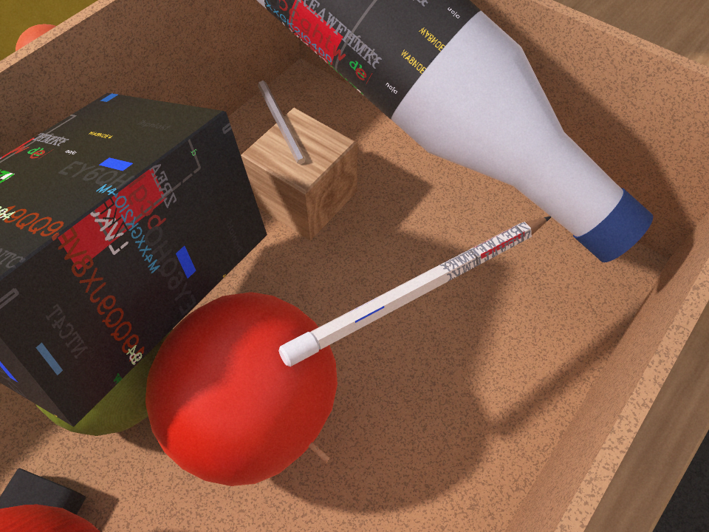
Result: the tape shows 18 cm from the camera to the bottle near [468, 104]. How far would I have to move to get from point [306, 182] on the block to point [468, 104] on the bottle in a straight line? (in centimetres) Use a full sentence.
Point [306, 182] on the block and point [468, 104] on the bottle are 8.2 cm apart.
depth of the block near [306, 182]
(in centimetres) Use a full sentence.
Relative to the camera, the block near [306, 182] sits at a depth of 24.1 cm.
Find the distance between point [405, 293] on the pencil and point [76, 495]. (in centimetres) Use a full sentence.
The distance from point [405, 293] on the pencil to point [76, 495] is 12.9 cm.
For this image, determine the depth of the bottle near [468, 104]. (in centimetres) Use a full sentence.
The range from the camera to the bottle near [468, 104] is 18 cm.
